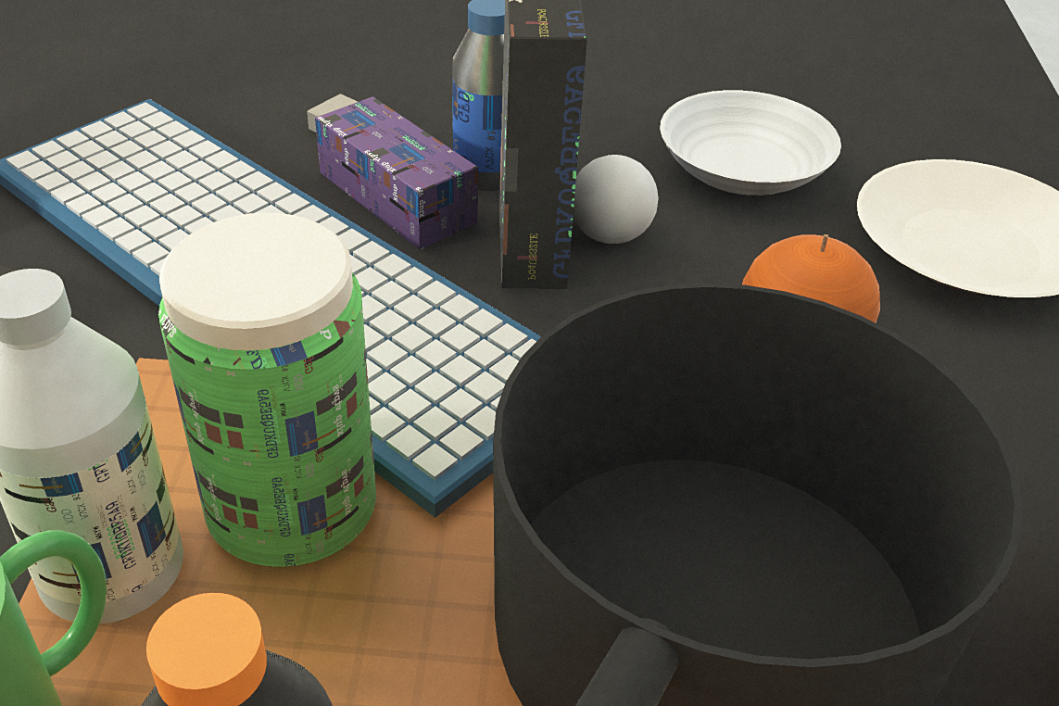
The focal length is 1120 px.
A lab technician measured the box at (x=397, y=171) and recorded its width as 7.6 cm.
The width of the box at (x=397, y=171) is 7.6 cm.
